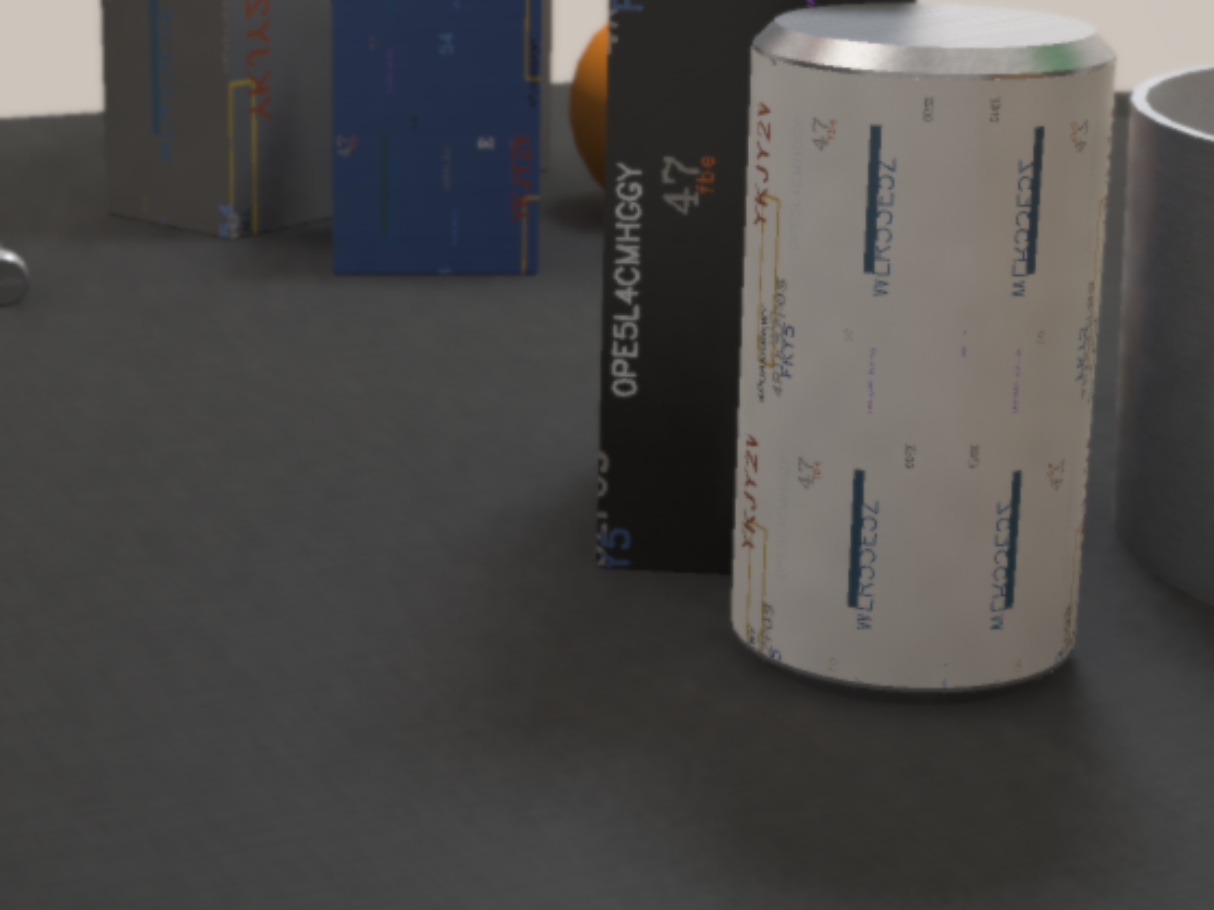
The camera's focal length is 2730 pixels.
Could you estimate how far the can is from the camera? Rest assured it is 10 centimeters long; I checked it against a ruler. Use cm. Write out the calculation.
True size ≈ 10.0 cm (given)
Endpoints: (909, 704), (935, 6)
Size in pixels = √((935 - 909)² + (704 - 6)²) = 698 px
Distance = focal length × true size / size in pixels = 2730 × 10.0 / 698 = 39.1 cm
